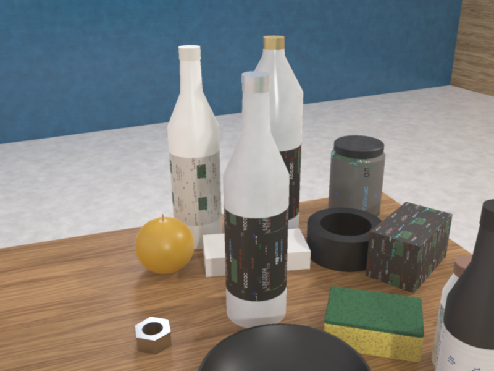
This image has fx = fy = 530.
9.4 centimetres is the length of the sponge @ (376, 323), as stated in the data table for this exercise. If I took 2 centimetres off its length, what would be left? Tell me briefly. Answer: Going by the figure you gave, it's 7.4 centimetres.
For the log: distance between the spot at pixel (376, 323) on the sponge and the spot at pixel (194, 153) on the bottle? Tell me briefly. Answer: I get 30.3 centimetres.
